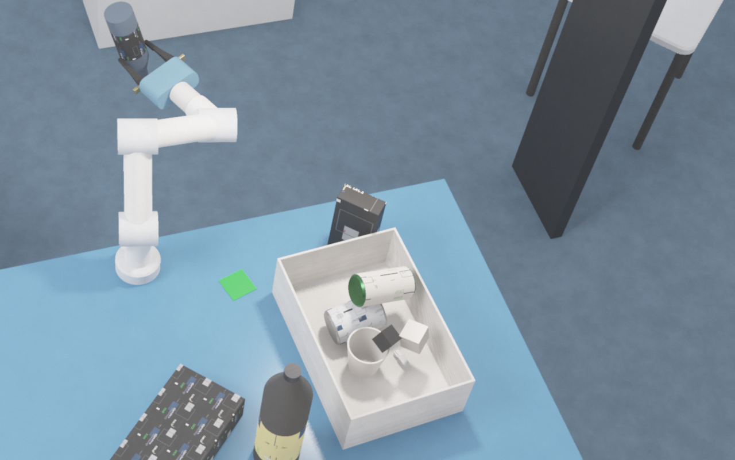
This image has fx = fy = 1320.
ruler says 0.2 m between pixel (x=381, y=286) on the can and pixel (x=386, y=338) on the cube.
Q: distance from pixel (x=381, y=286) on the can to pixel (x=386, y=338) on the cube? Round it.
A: 0.2 m.
